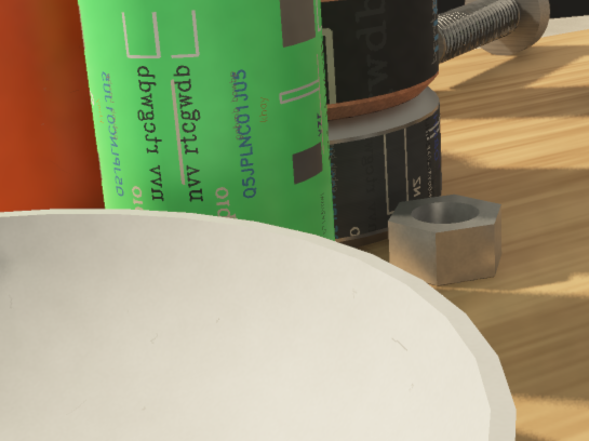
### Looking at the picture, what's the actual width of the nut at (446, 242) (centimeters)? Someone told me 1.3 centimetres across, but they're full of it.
2.7 centimetres.

